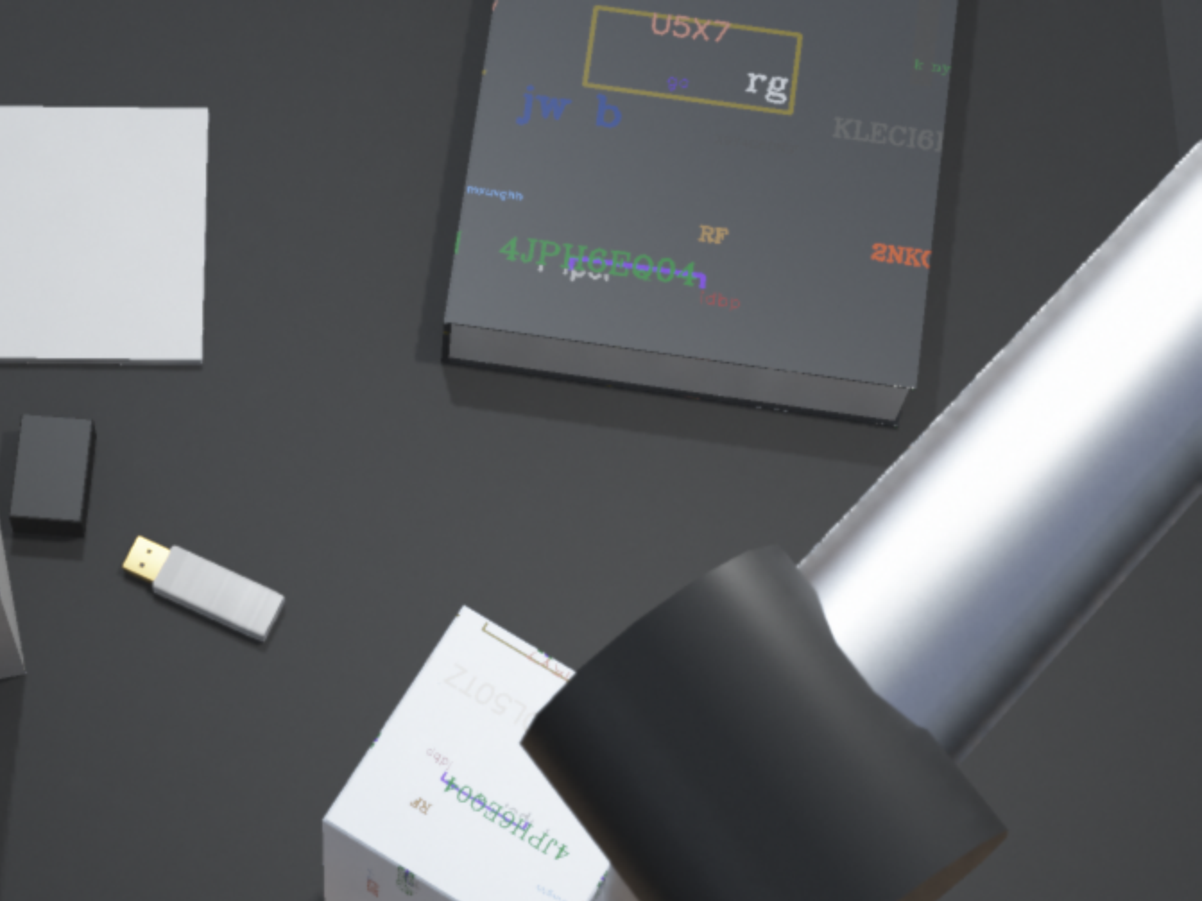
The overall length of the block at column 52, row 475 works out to 0.039 metres.
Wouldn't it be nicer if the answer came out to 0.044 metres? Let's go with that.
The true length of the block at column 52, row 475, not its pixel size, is 0.039 metres.
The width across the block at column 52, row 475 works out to 0.025 metres.
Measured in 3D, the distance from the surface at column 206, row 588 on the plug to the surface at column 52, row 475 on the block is 0.063 metres.
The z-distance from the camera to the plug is 1.037 metres.
